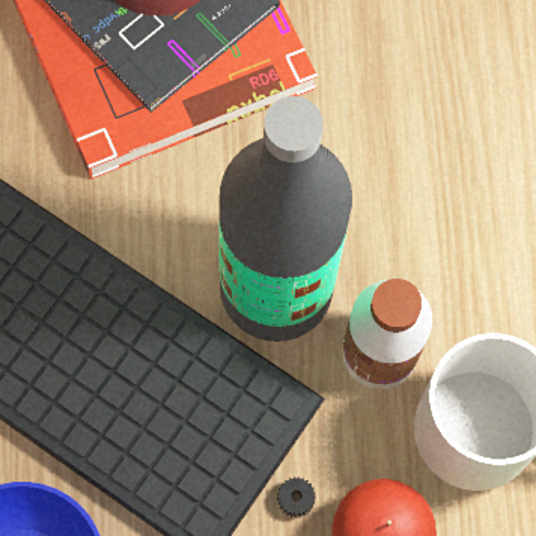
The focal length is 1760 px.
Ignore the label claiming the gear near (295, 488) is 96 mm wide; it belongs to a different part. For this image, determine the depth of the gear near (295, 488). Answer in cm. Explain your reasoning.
True size ≈ 2.4 cm
Edges: (282, 483), (309, 510)
Apparent size = √((309 - 282)² + (510 - 483)²) = 38 px
Distance = focal length × true size / apparent size = 1760 × 2.4 / 38 = 111.2 cm
